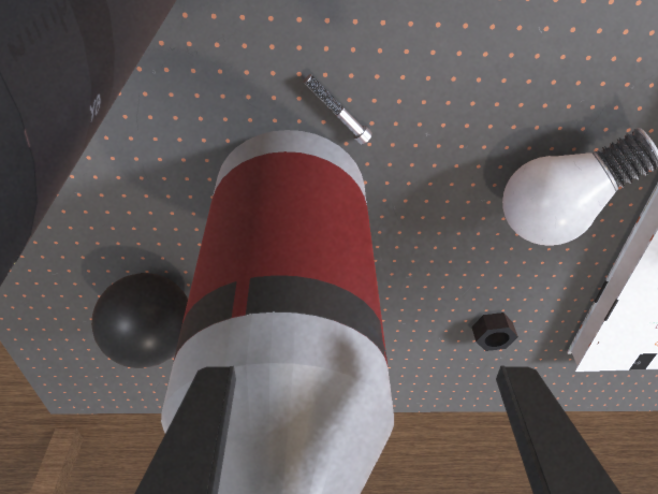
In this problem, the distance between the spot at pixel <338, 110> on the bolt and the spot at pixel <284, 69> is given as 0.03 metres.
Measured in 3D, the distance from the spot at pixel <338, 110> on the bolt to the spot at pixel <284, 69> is 0.03 metres.
